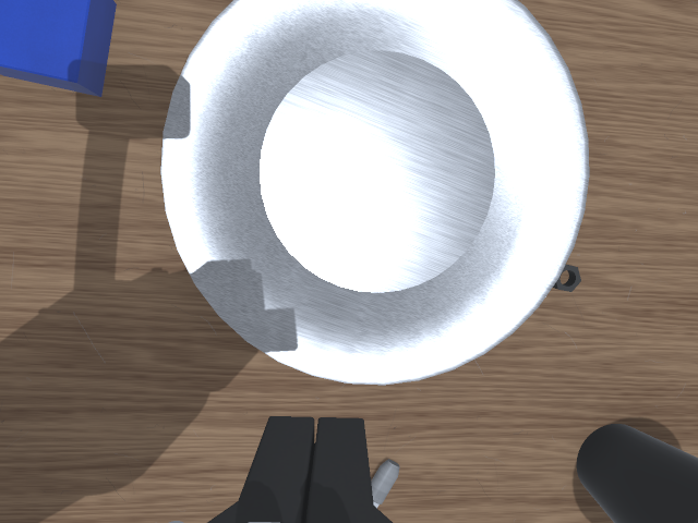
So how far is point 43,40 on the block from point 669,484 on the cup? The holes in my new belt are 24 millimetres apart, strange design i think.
Measured in 3D, the distance from point 43,40 on the block to point 669,484 on the cup is 381 millimetres.
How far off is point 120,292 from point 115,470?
In the real scene, point 115,470 and point 120,292 are separated by 106 millimetres, point to point.
